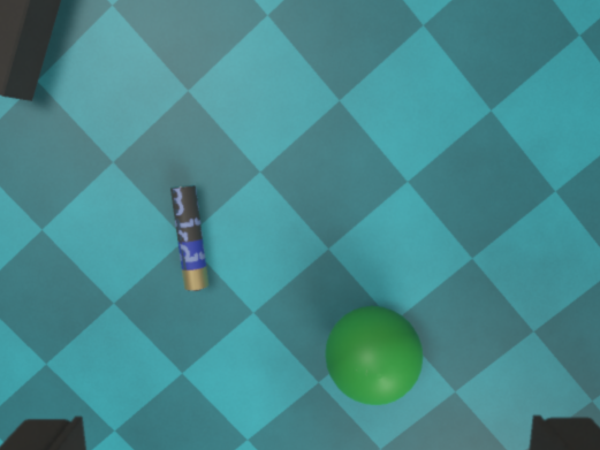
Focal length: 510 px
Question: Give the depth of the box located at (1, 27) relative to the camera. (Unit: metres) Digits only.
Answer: 0.19

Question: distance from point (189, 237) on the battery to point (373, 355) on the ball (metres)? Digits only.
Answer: 0.089

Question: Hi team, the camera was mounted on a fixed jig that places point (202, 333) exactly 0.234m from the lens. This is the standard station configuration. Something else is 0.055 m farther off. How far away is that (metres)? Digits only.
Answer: 0.289

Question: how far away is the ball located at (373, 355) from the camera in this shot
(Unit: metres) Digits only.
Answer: 0.192

